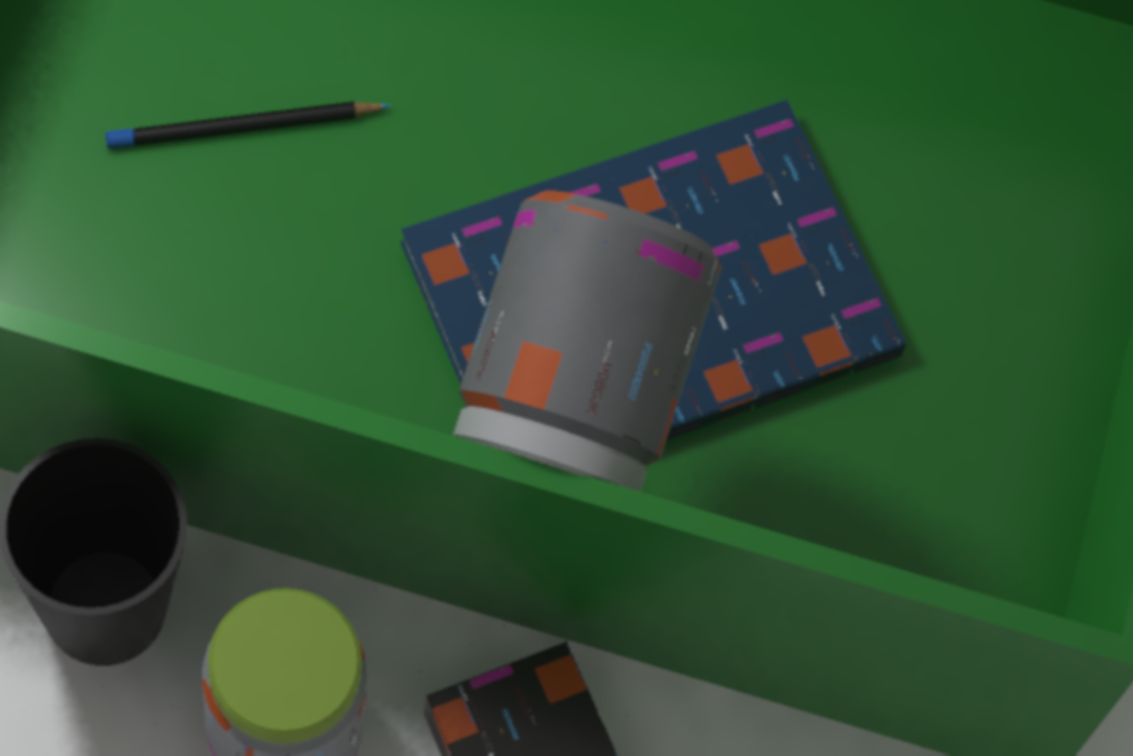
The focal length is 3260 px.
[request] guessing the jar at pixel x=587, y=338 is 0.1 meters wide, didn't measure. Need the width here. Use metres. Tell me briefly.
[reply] Approximately 0.09 meters.
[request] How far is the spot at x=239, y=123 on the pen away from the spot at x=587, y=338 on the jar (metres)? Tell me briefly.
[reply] Approximately 0.3 meters.
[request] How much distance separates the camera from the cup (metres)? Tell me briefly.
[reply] It's roughly 1.46 meters from the lens.
